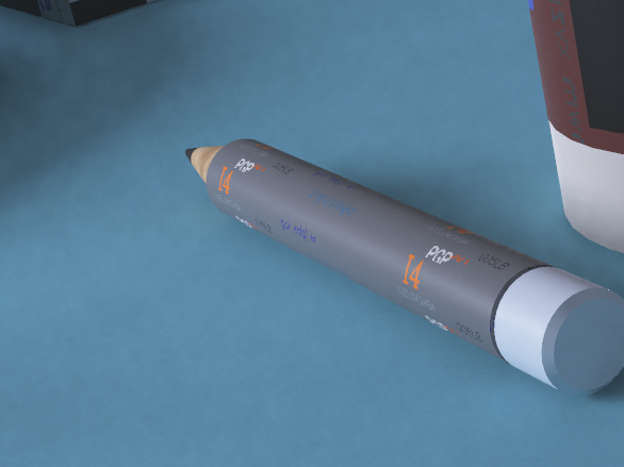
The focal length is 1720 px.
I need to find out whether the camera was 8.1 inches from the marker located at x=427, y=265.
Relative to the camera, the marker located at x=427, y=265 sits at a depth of 8.5 inches.
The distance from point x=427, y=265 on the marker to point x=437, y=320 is 0.3 inches.
